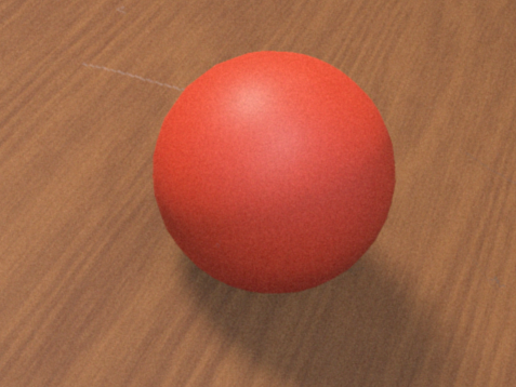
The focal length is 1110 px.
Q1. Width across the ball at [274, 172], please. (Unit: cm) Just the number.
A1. 4.1

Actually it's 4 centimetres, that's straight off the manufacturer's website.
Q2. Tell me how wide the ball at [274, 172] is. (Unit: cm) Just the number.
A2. 4

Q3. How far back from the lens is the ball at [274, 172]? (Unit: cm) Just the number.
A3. 17.2

